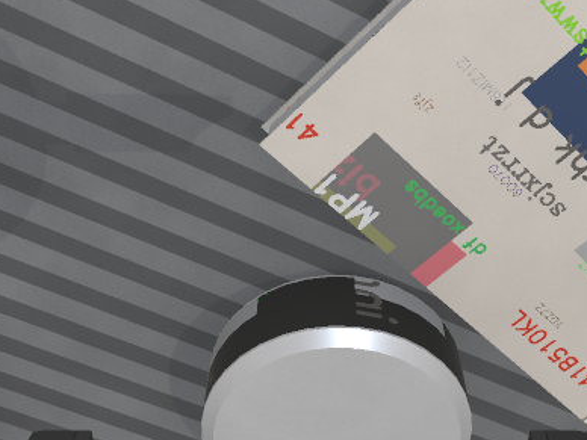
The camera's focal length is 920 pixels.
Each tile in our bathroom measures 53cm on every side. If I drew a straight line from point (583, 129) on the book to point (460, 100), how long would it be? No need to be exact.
4cm
